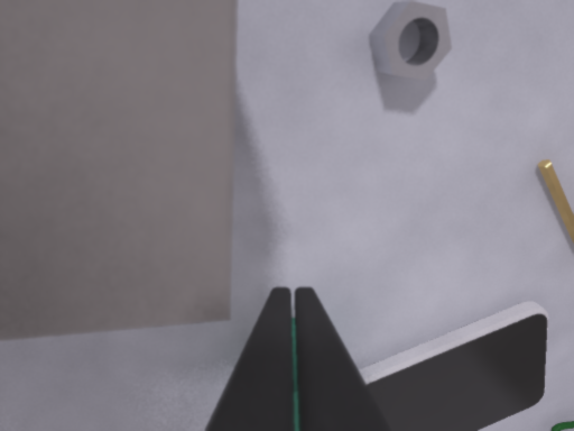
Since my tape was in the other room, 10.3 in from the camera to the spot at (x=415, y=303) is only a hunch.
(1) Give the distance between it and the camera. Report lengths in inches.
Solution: 6.7
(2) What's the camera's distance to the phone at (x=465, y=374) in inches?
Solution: 7.3
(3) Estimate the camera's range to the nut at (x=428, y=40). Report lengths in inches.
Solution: 4.7
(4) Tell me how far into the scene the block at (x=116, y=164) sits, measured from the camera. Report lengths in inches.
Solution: 2.4
